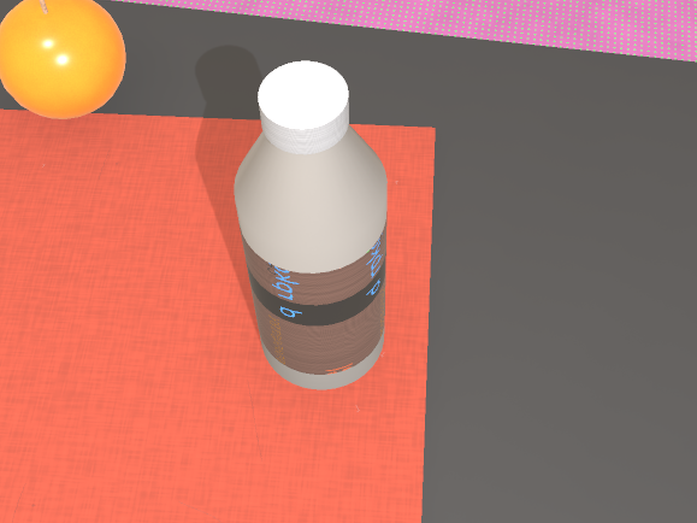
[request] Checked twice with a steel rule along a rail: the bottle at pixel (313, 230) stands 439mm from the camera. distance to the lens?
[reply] 439mm
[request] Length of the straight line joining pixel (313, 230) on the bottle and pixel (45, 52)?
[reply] approximately 256mm
